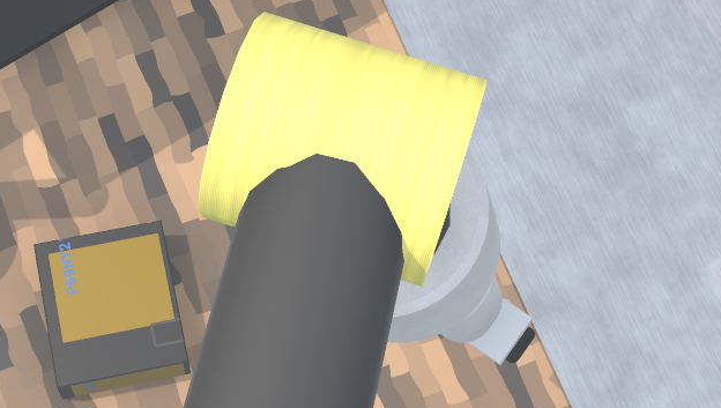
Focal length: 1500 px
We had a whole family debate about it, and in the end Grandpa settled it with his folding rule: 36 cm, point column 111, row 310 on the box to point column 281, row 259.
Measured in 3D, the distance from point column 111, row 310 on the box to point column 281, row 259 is 36 cm.
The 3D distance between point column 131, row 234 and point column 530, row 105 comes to 74.4 cm.
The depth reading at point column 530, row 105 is 137.1 cm.
